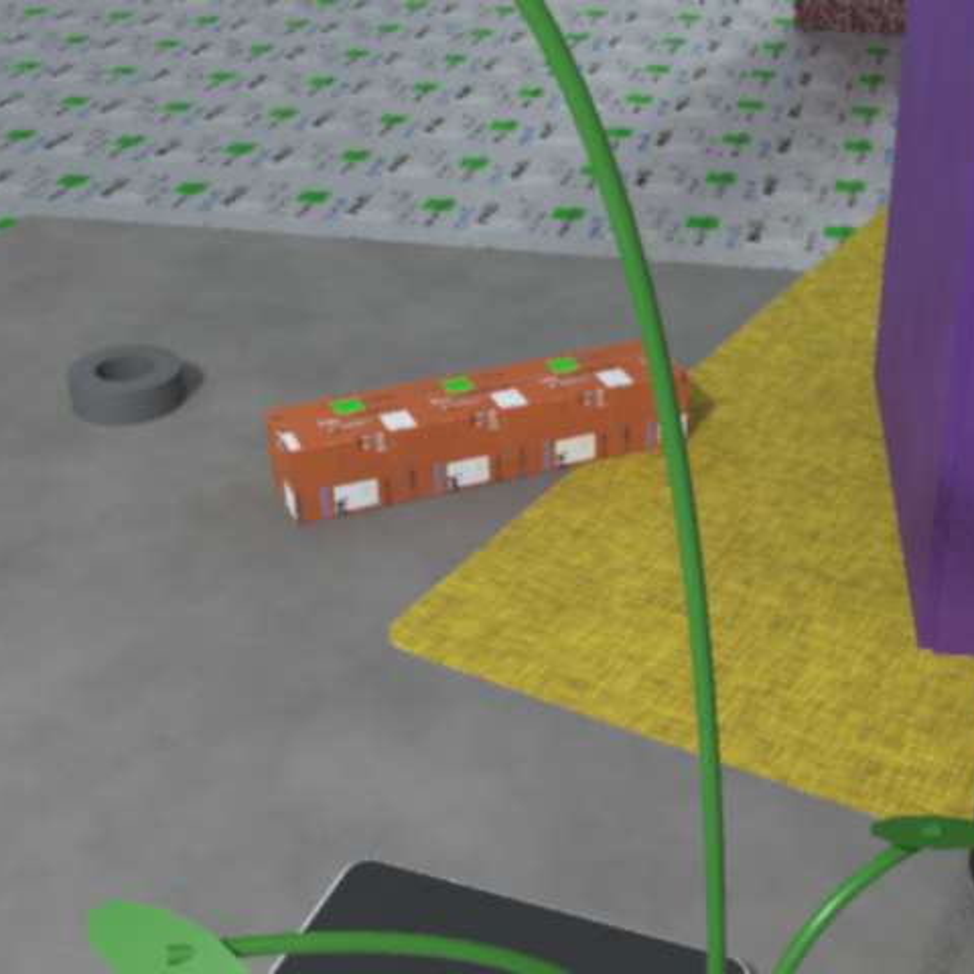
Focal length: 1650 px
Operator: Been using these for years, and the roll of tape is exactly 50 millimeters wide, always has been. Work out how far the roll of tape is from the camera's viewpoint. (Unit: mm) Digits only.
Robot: 743
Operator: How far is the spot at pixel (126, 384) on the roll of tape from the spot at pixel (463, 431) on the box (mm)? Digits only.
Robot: 172
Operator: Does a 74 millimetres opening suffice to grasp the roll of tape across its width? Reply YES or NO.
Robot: YES
